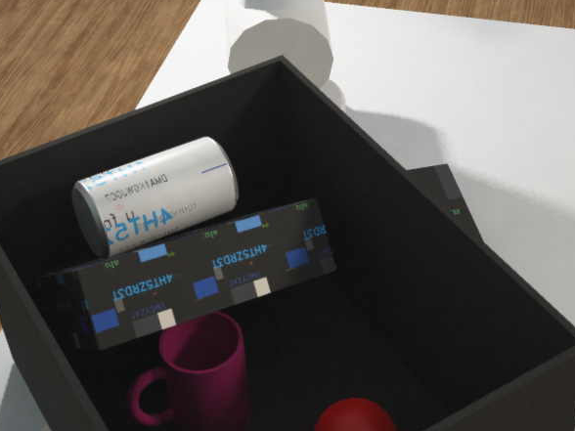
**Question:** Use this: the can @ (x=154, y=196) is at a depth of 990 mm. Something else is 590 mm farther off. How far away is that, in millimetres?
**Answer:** 1580 mm

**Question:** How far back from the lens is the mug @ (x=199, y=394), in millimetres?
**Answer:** 1004 mm

